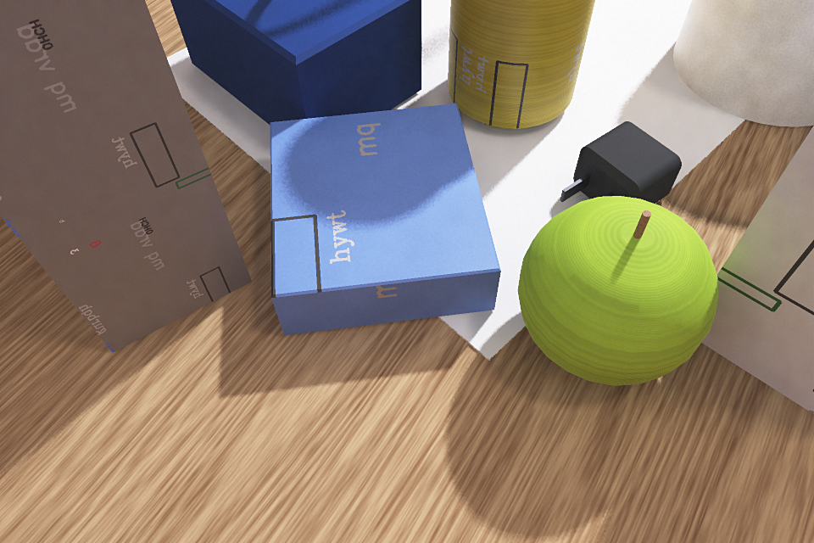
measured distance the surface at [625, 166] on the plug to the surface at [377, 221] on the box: 10.2 cm
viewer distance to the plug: 25.7 cm
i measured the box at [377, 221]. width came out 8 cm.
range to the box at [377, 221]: 24 cm
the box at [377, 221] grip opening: 8 cm
